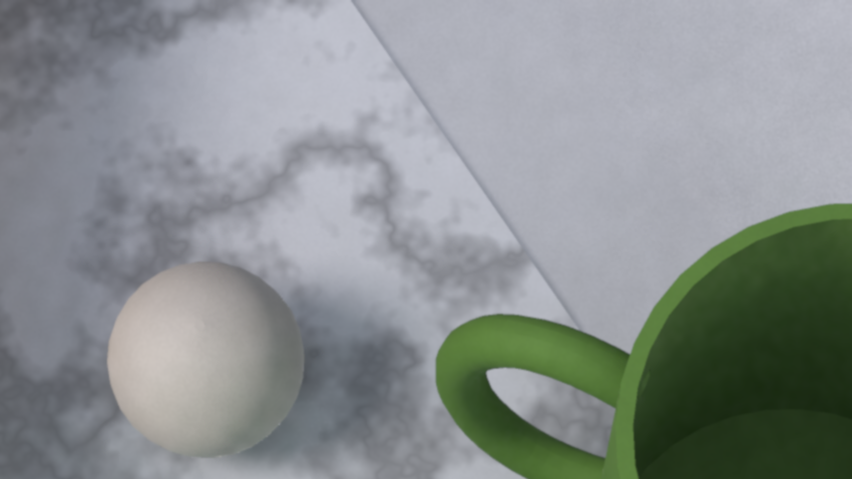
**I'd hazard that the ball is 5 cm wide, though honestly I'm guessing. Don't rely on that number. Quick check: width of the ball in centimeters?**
4 cm

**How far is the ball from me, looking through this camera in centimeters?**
59 cm

